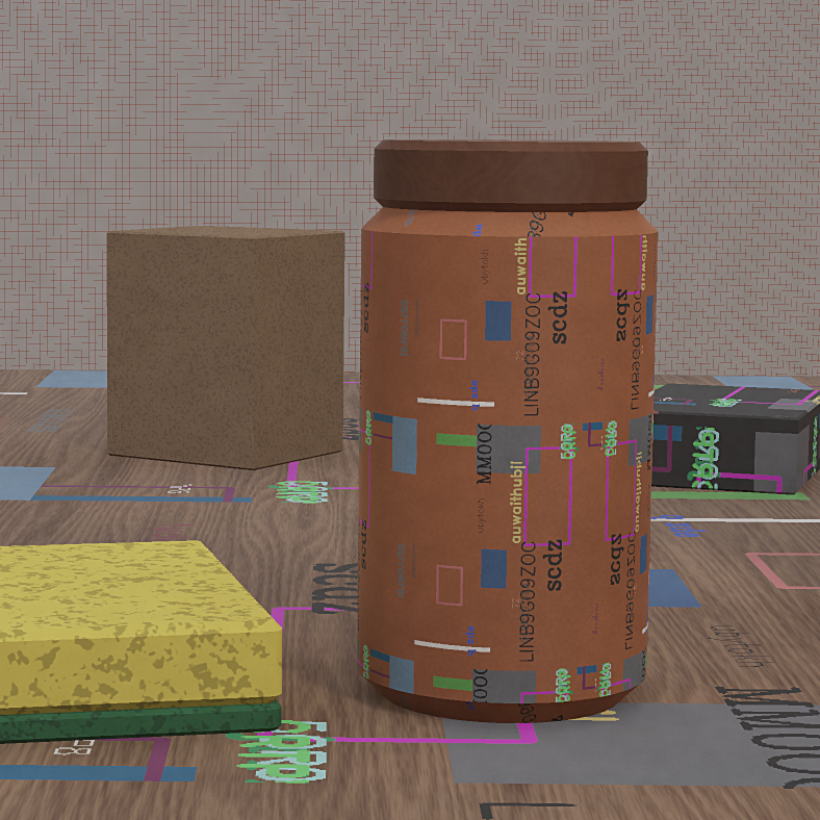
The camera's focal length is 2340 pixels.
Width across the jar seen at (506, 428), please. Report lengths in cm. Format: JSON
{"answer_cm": 6.5}

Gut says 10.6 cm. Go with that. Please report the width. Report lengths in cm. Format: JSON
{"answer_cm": 6.5}

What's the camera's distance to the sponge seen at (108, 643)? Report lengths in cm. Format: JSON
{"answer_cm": 49.6}

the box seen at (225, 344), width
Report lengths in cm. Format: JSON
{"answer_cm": 9.3}

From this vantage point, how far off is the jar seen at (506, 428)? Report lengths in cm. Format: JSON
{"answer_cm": 50.1}

